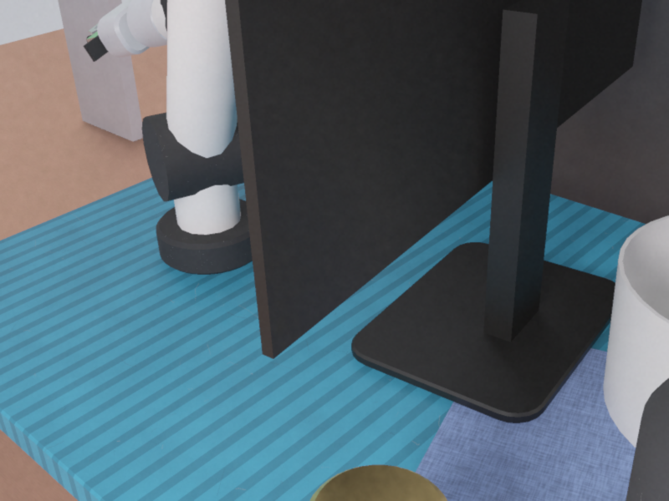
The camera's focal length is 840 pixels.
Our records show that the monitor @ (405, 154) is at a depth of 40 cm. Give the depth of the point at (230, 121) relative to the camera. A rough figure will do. 58 cm
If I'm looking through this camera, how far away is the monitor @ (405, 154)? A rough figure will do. 40 cm
